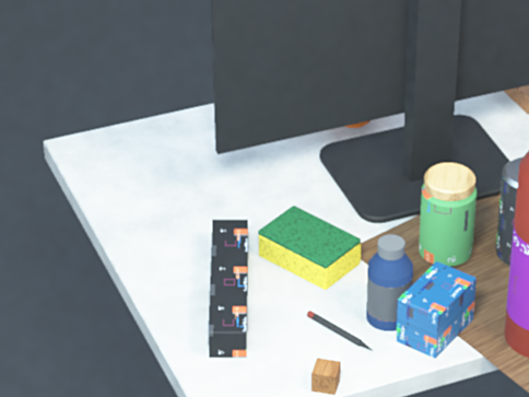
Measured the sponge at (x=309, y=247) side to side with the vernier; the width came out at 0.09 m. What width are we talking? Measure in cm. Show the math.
Real size = 9.0 cm (as stated)
There's nothing to calculate: the width is 9.0 cm.
